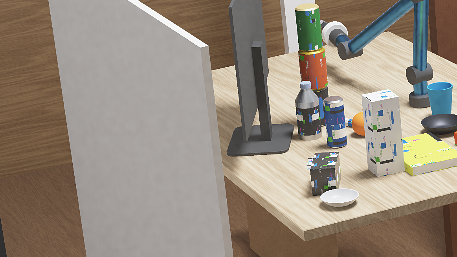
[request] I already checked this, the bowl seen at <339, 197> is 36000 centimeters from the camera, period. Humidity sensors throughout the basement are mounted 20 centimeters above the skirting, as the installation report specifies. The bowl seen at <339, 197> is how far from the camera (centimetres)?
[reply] 36000 centimeters can't be right. It looks like about 417 centimeters.
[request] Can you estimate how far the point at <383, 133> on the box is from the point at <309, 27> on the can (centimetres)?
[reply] 48 centimeters
